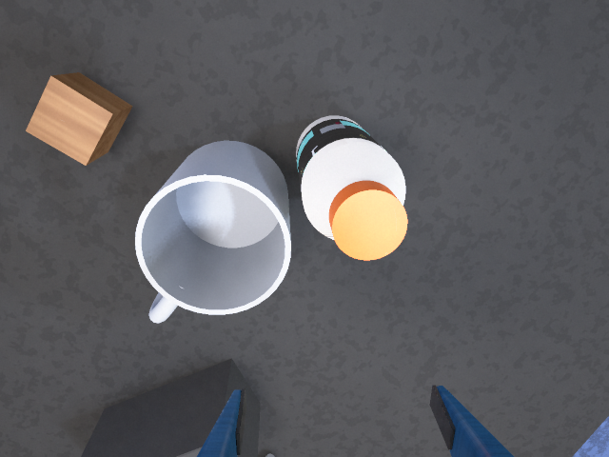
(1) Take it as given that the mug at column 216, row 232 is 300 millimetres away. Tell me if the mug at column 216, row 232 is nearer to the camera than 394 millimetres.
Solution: Yes.
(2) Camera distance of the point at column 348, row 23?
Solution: 257 millimetres.
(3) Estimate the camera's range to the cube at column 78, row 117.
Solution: 237 millimetres.
